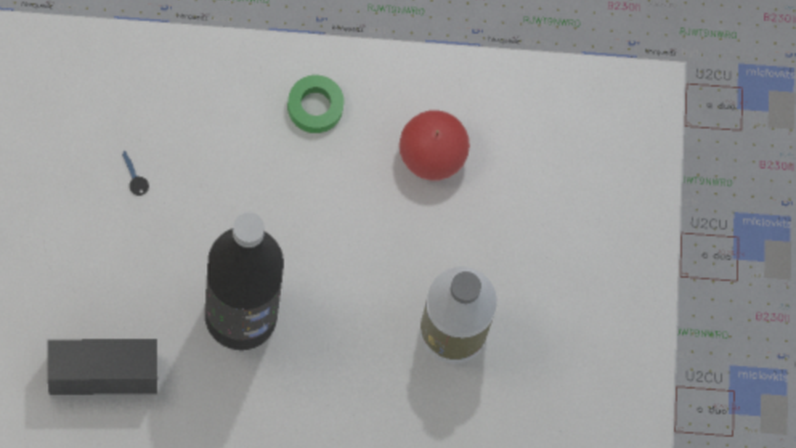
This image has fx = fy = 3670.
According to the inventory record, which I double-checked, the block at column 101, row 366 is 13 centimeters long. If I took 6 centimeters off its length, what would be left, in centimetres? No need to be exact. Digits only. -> 7
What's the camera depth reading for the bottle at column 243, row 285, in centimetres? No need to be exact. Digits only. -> 429
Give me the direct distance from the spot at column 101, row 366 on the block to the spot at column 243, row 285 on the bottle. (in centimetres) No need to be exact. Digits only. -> 25
